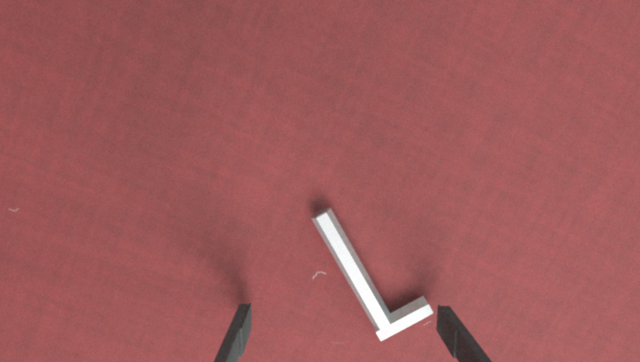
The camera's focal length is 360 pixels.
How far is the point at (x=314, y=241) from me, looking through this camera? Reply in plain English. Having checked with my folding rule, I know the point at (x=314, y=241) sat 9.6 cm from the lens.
No need to estimate: it's 9.6 cm.

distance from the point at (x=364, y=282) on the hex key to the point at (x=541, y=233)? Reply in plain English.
Straight line: 5.1 cm.

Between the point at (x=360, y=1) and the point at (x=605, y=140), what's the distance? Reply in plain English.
7.4 cm

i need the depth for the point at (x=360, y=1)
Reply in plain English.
It's 8.7 cm away.

